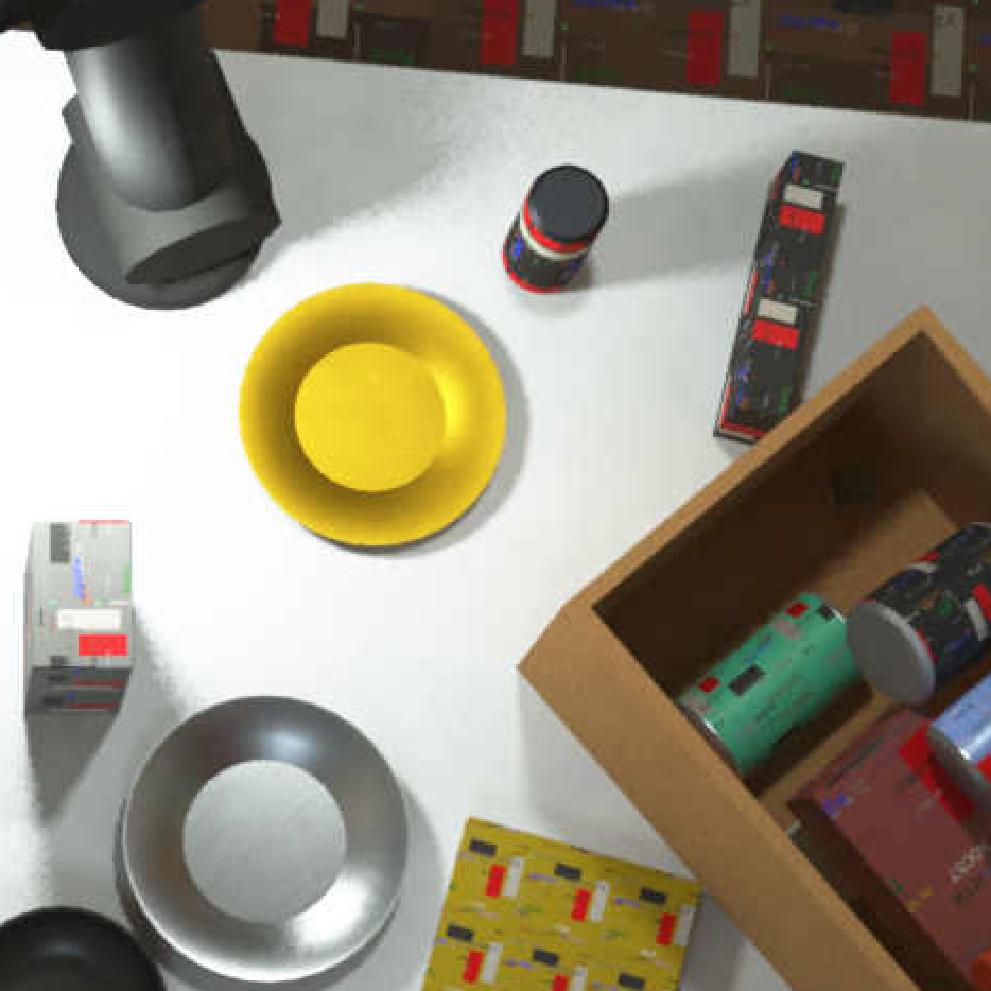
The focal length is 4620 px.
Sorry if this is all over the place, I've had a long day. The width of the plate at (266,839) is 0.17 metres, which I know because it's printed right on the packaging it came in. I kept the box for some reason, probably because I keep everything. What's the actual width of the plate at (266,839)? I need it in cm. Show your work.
Physical size: about 17.0 cm (as stated)
So the width is 17.0 cm.
